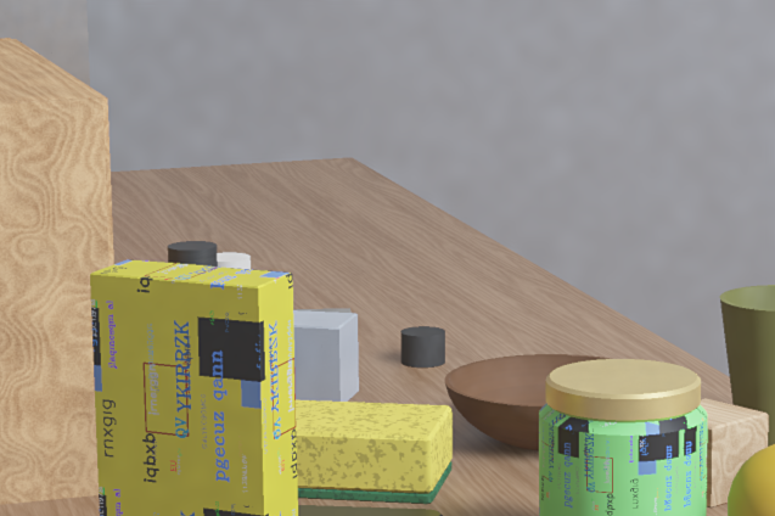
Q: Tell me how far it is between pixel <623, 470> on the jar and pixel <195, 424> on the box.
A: 0.7 ft
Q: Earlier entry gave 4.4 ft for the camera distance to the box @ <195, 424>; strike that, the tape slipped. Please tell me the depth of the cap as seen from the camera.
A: 5.7 ft
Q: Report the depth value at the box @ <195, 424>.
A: 4.1 ft
